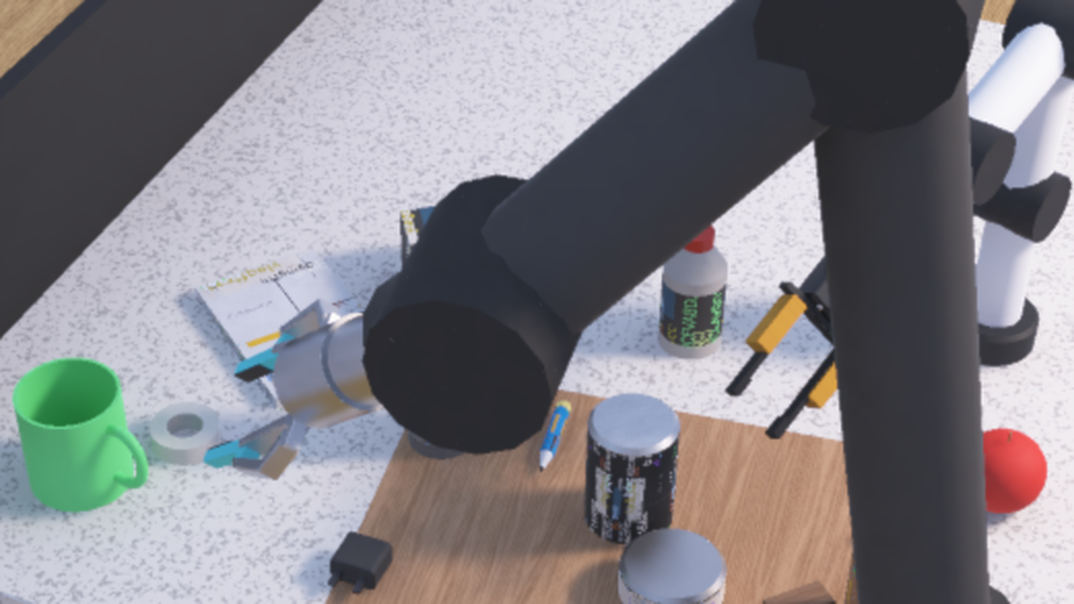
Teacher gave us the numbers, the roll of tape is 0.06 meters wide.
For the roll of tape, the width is 0.06 meters.
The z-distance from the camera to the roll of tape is 1.91 meters.
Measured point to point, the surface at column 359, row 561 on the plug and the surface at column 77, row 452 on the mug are 0.25 meters apart.
